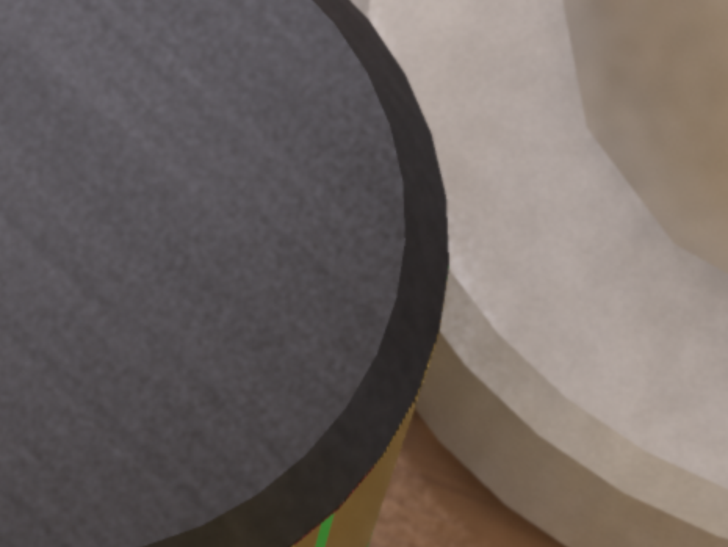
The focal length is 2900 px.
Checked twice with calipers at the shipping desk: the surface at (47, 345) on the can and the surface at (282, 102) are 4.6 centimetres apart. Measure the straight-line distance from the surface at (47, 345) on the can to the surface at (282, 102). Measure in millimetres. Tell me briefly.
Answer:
I get 46 mm.
